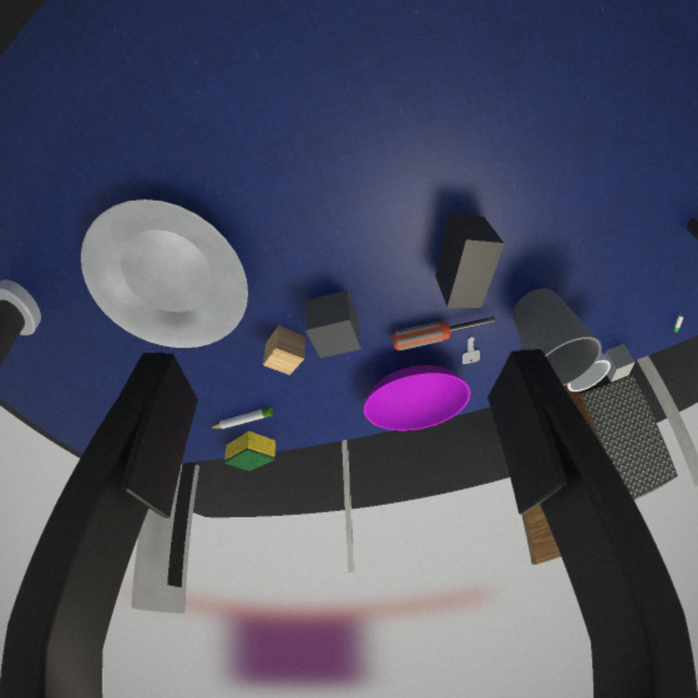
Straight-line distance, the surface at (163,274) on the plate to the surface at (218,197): 106 mm.
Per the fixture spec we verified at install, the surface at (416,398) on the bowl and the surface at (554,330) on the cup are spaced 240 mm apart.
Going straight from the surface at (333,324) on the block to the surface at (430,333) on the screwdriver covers 116 mm.
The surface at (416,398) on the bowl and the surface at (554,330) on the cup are 240 mm apart.
